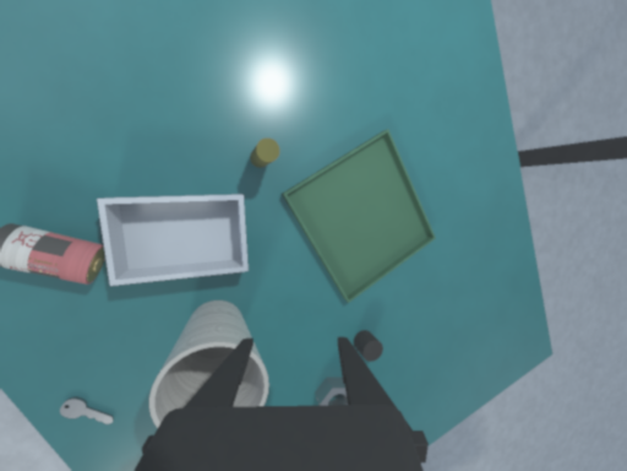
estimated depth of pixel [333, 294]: 320 millimeters.
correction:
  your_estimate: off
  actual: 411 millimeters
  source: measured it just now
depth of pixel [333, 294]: 411 millimeters.
